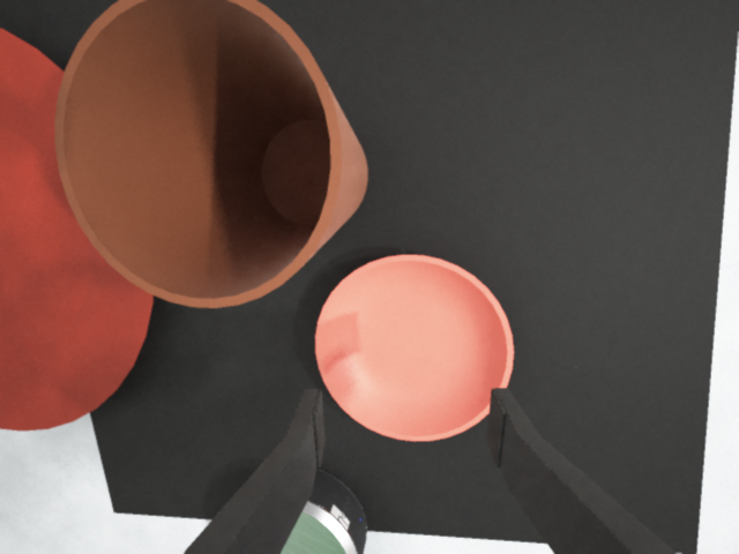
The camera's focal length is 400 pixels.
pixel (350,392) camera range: 23 centimetres.
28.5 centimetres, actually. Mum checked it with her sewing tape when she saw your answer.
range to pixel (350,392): 28.5 centimetres.
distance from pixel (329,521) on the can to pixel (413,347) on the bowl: 13.6 centimetres.
